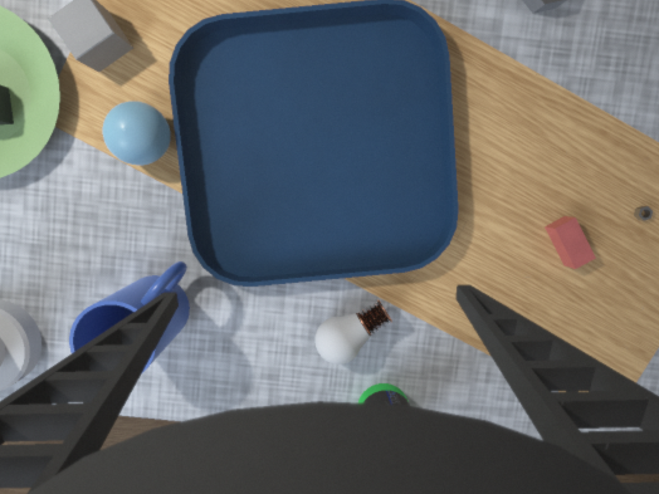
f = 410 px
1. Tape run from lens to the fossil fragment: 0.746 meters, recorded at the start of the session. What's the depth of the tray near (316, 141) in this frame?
about 0.397 meters
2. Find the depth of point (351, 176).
about 0.404 meters
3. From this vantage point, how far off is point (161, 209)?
about 0.403 meters
